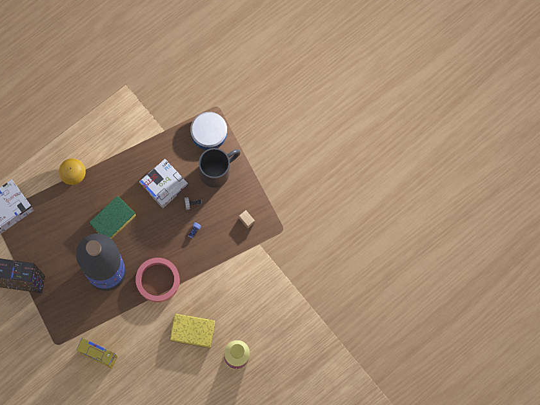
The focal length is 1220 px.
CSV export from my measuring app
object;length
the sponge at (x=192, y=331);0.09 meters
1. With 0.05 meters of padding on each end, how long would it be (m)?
0.19
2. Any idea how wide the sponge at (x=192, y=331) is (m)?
0.06
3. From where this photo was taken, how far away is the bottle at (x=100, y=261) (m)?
2.48
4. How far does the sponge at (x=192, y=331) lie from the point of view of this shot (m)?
2.7
